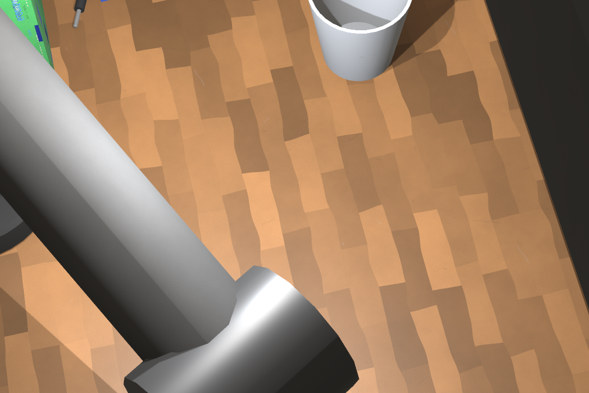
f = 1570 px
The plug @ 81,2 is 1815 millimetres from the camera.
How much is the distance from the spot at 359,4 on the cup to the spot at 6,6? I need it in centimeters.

40.7 centimeters

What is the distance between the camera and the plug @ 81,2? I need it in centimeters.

181.5 centimeters

